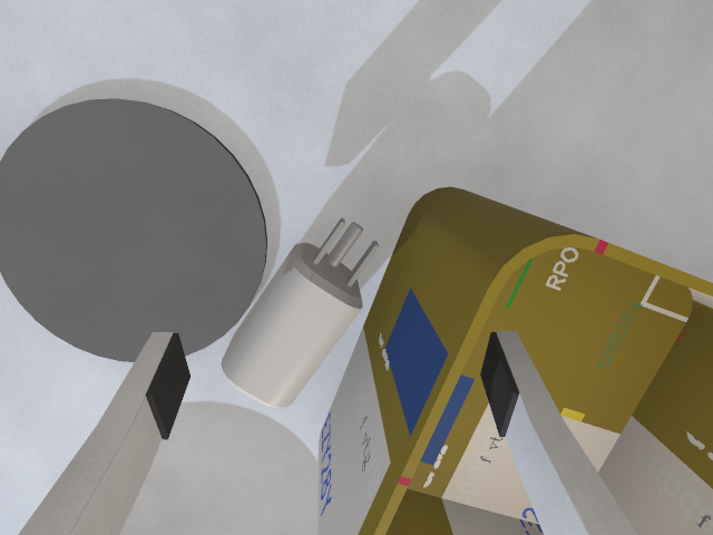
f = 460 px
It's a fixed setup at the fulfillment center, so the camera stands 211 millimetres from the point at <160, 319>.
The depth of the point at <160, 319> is 211 millimetres.
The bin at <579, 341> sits 230 millimetres from the camera.
